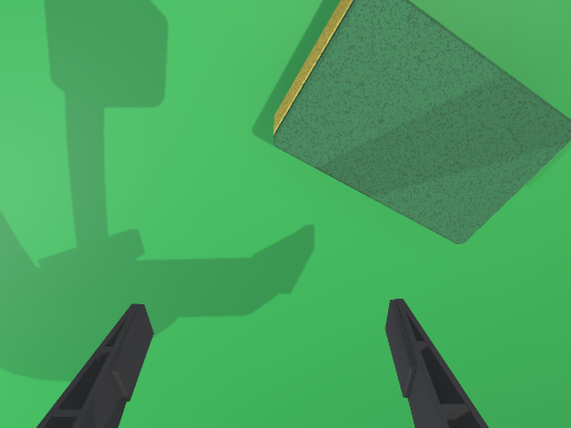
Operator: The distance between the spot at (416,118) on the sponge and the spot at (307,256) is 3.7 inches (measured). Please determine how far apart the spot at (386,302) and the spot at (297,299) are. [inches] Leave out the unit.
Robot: 2
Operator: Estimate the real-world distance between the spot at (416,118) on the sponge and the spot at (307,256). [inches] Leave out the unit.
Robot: 3.7
